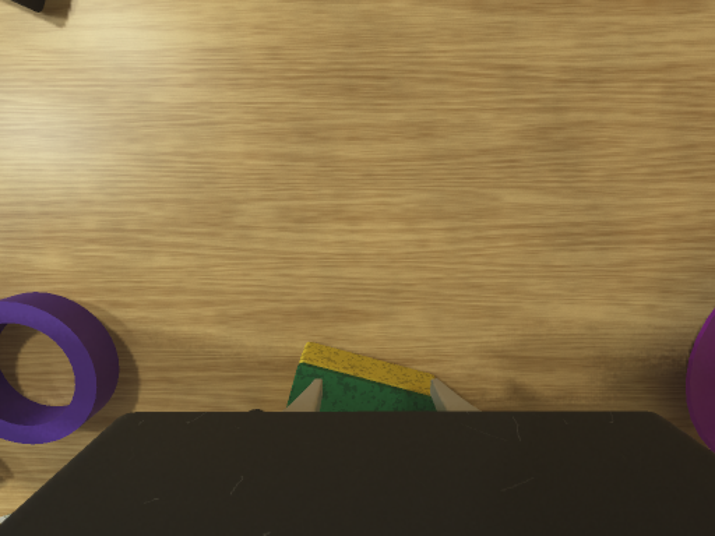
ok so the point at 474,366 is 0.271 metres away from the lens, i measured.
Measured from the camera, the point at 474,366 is 0.271 metres away.
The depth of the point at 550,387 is 0.274 metres.
